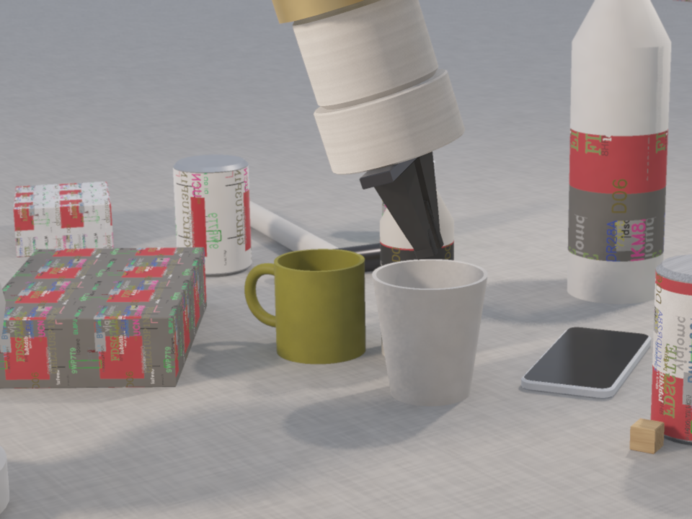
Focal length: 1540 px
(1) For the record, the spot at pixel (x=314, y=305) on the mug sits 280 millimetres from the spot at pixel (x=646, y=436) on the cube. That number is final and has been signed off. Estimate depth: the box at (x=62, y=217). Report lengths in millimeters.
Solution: 1454 millimetres
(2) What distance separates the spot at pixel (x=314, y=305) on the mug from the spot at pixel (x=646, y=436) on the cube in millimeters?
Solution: 280 millimetres
